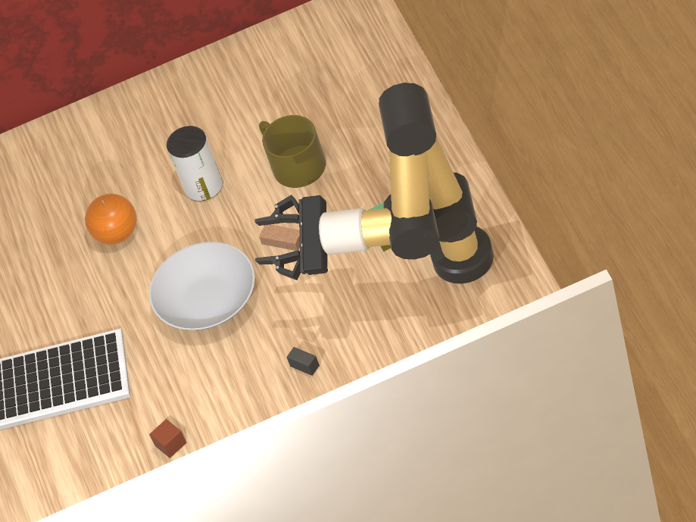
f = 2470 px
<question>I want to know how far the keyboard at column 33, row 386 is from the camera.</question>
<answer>3.89 m</answer>
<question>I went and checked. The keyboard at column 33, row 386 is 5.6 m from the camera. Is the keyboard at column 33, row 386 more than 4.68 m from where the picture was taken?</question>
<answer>yep</answer>
